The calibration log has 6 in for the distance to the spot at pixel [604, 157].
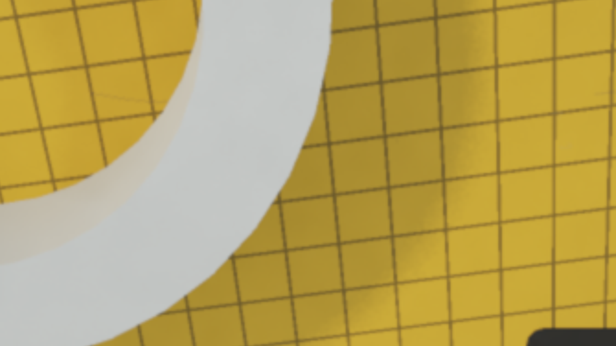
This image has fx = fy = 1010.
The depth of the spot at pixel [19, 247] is 5 in.
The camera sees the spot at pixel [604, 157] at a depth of 6 in.
